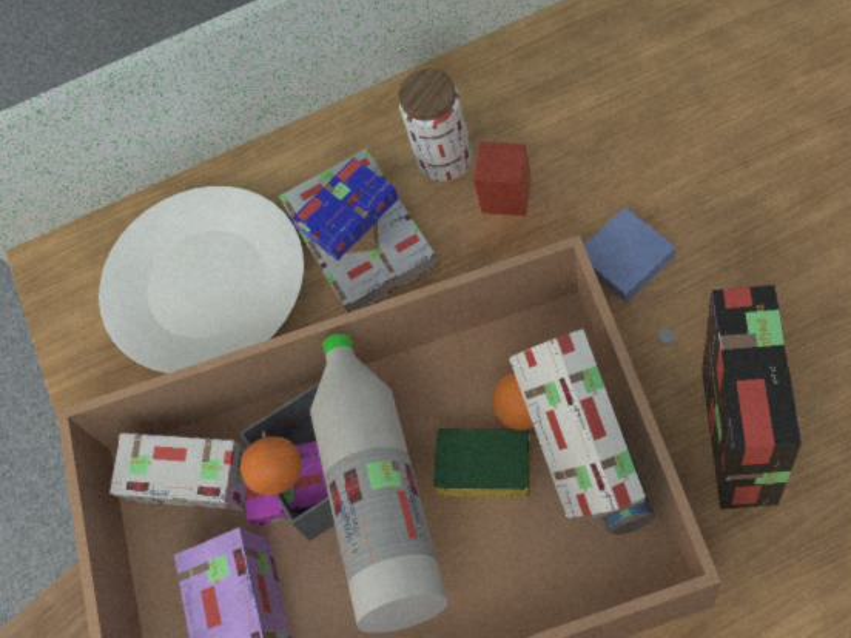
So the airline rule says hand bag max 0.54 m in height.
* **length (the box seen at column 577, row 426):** 0.176 m
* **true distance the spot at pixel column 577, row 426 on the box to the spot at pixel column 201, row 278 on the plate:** 0.555 m
